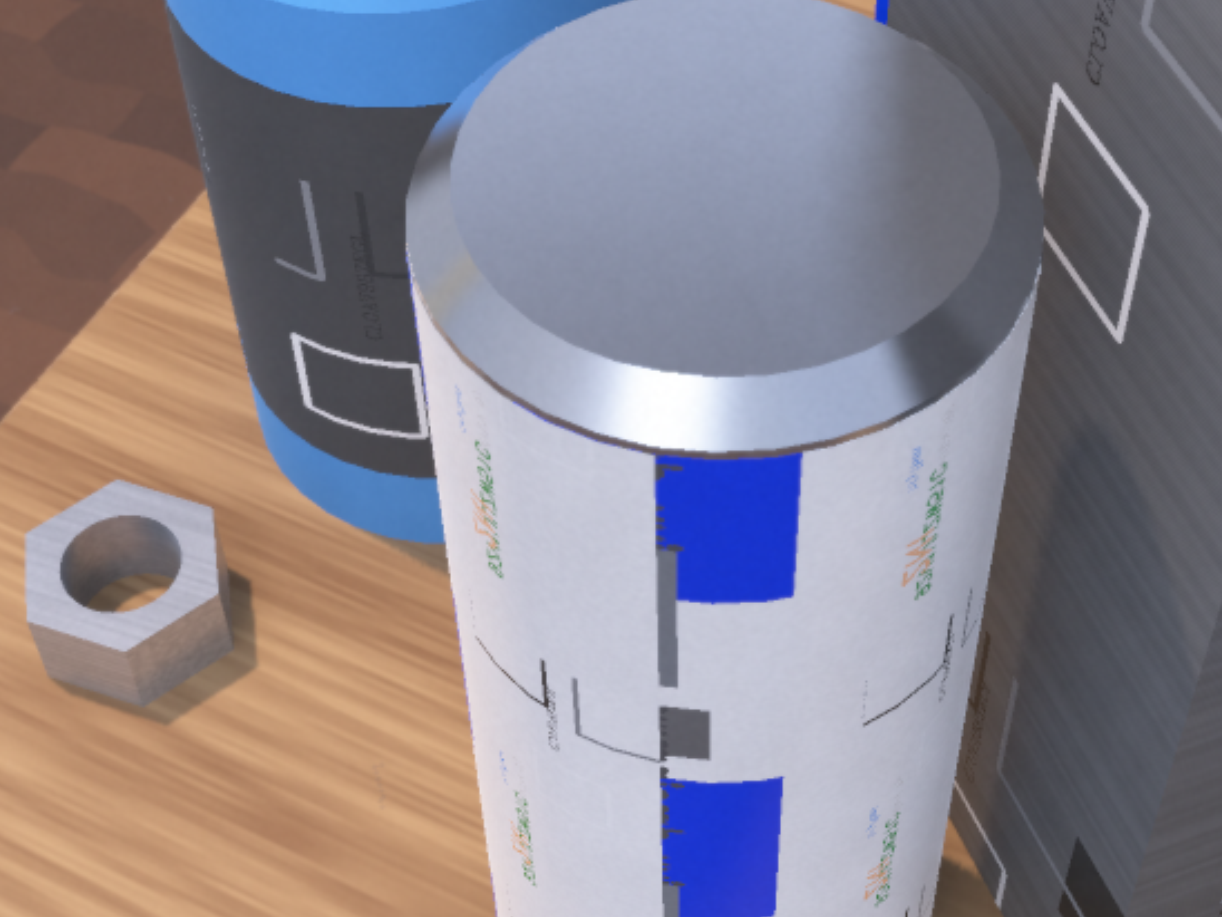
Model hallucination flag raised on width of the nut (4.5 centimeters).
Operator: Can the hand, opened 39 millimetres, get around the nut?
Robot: yes
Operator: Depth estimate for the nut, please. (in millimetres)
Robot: It's about 335 millimetres away.
